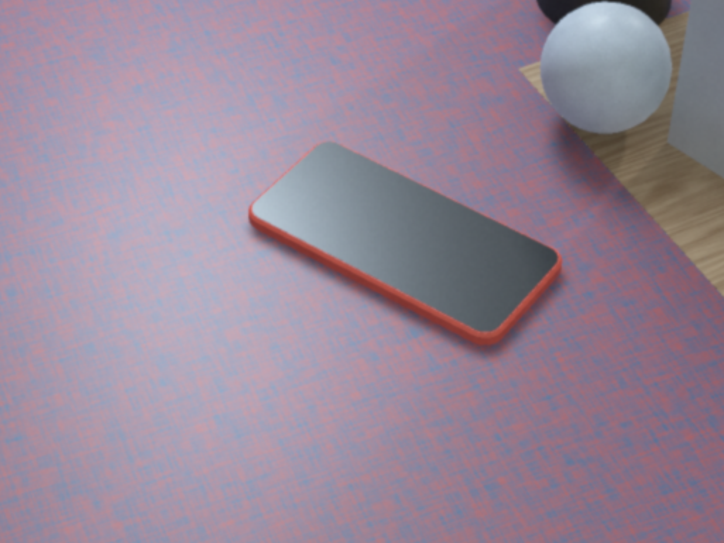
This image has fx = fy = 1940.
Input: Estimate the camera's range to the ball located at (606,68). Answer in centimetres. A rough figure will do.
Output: 96 centimeters.
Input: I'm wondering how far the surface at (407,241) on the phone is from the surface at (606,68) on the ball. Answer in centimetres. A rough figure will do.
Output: 13 centimeters.
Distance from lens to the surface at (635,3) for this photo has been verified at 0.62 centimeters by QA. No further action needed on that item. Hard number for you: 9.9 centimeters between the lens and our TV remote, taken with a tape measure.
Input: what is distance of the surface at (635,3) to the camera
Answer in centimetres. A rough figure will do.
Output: That 0.62 centimeters doesn't fit this picture. I'd estimate 104 centimeters.
